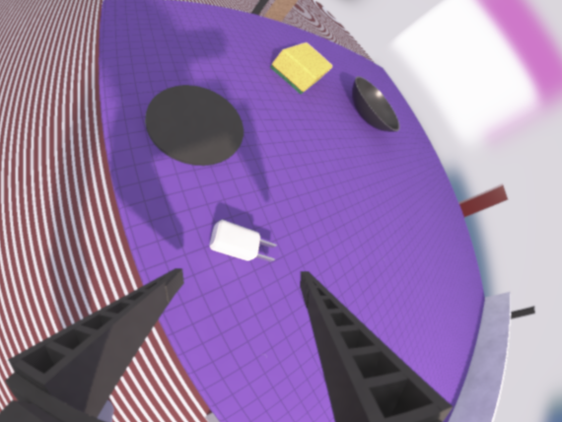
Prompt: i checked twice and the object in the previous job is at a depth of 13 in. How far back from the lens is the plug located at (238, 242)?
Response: ~7 in

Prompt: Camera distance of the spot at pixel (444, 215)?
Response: ~21.4 in

